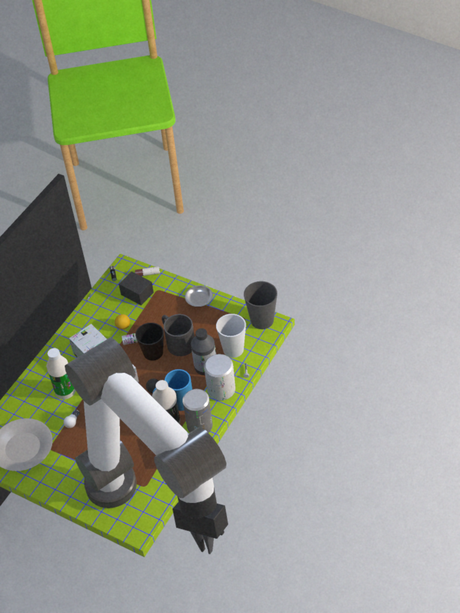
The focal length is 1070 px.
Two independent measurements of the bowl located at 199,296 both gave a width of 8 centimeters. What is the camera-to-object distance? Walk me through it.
Actual size = 8.0 cm (given)
Edges: (185, 296), (212, 296)
Size in pixels = 212 - 185 = 27 px
Depth = focal length * actual size / size in pixels = 1070 * 8.0 / 27 = 317.0 cm
